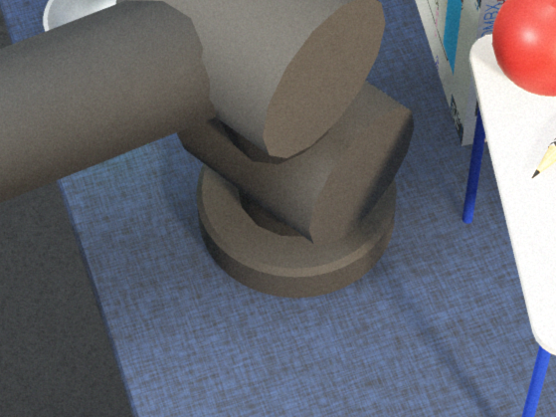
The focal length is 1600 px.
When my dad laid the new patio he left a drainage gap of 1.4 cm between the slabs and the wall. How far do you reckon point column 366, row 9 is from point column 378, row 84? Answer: 30.5 cm
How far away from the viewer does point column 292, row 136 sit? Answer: 87.1 cm
